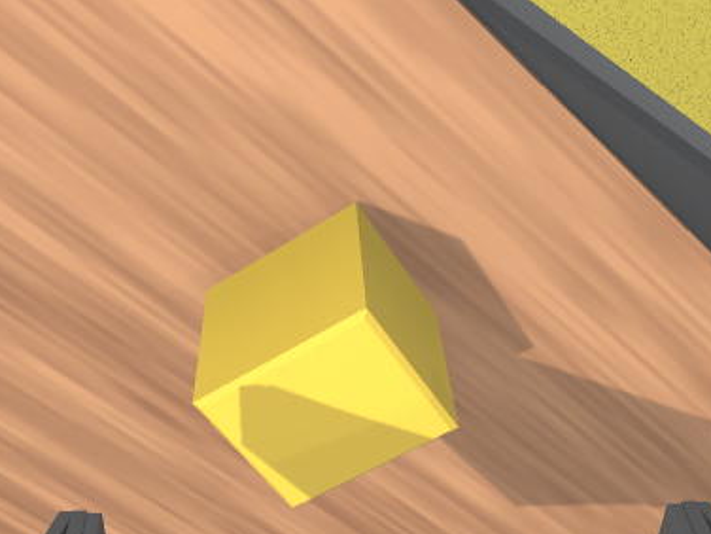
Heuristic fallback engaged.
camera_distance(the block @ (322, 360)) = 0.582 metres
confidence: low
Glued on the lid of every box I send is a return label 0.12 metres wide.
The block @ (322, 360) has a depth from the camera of 0.147 metres.
